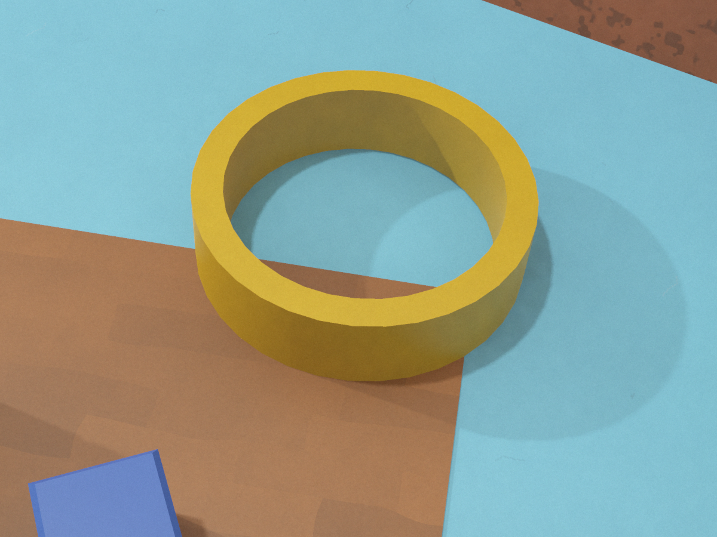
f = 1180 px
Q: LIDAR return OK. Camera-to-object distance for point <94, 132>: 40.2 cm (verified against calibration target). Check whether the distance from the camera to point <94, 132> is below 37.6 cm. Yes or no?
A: no
